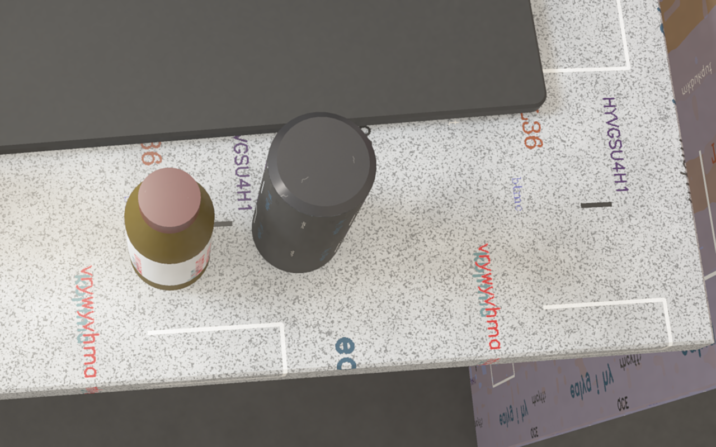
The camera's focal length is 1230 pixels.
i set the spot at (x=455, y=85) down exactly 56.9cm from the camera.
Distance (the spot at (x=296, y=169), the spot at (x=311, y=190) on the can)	1cm
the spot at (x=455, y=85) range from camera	56.9cm
